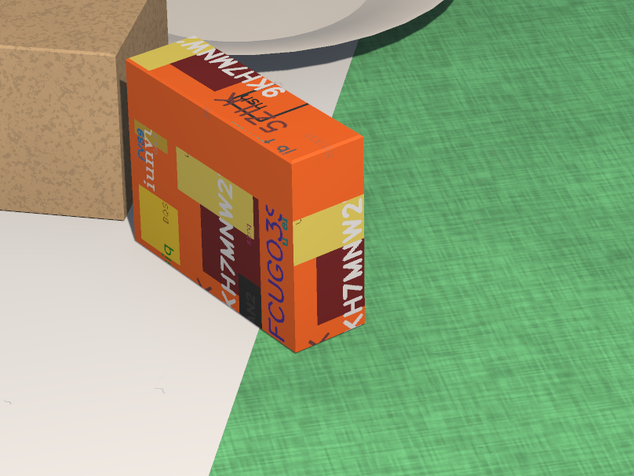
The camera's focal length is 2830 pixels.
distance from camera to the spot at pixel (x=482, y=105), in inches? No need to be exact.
42 in
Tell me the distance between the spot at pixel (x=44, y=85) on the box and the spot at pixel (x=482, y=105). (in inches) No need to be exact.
7 in
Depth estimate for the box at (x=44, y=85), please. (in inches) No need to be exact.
38 in
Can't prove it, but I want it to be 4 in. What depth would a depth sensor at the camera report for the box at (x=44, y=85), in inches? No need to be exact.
38 in
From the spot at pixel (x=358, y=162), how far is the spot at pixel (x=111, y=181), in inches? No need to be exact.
5 in
